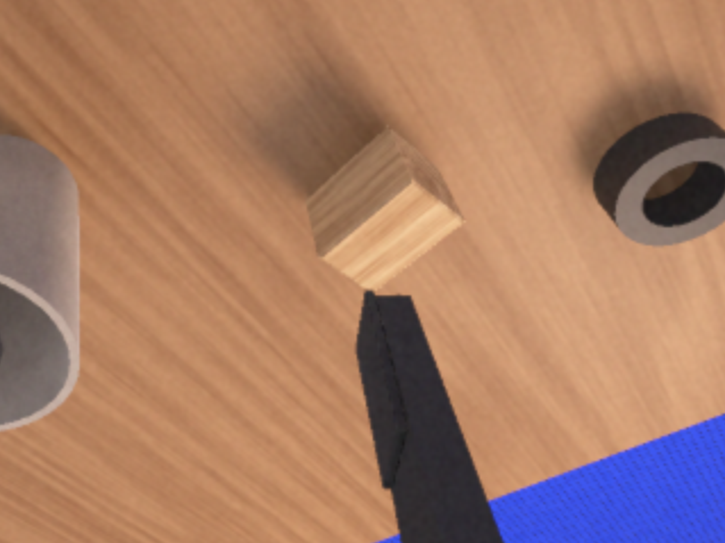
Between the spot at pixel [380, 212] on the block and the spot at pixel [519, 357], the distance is 6.4 inches.
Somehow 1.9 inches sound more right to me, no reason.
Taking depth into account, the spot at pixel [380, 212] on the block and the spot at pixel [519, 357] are 6.4 inches apart.
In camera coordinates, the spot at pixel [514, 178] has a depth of 11.8 inches.
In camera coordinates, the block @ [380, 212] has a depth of 9.9 inches.
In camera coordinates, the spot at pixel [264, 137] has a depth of 10.3 inches.
